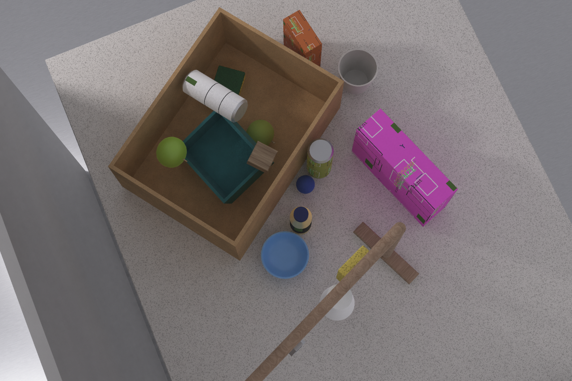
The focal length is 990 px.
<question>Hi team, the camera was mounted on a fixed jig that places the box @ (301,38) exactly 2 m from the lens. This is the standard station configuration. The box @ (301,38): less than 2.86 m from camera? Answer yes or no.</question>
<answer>Yes</answer>
